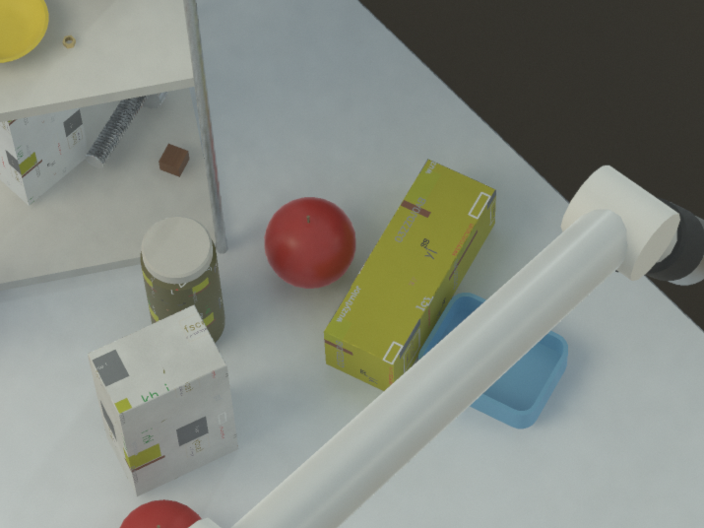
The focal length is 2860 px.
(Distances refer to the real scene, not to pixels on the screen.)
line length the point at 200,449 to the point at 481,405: 0.25 meters.
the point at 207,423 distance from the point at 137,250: 0.23 meters.
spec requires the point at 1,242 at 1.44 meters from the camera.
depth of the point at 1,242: 2.63 meters.
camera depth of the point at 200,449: 2.5 meters.
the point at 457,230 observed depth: 2.57 meters.
